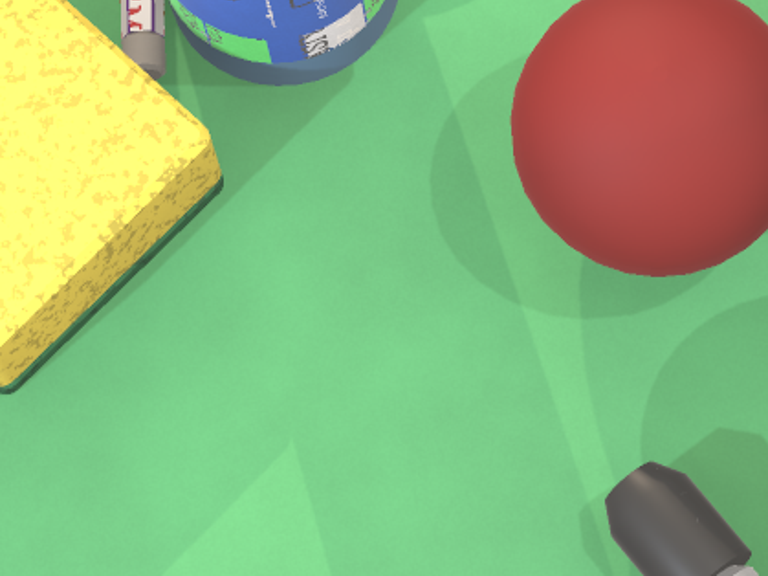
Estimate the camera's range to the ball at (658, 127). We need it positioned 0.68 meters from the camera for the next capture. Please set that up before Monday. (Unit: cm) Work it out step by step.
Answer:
Real span ≈ 6.5 cm
Edges: (554, 232), (764, 22)
Span in pixels = √((764 − 554)² + (232 − 22)²) = 297 px
Focal length ≈ 3810 px
Distance = focal length × real span ÷ span in pixels = 3810 × 6.5 ÷ 297 = 83.4 cm
